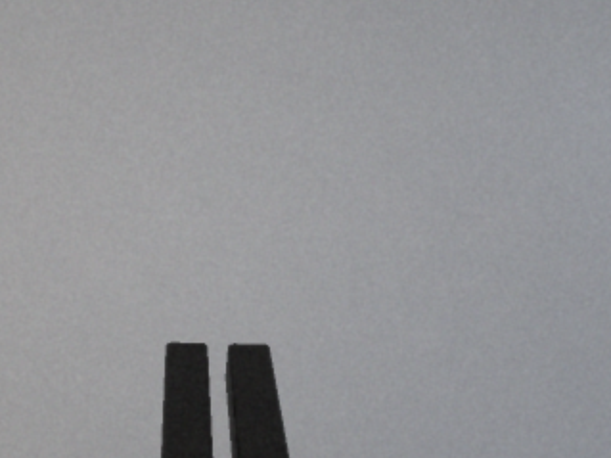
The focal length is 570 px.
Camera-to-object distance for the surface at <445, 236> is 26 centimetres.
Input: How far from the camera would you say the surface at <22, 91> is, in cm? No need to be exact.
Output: It's 19 centimetres away.
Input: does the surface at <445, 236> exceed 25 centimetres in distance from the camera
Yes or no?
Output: yes
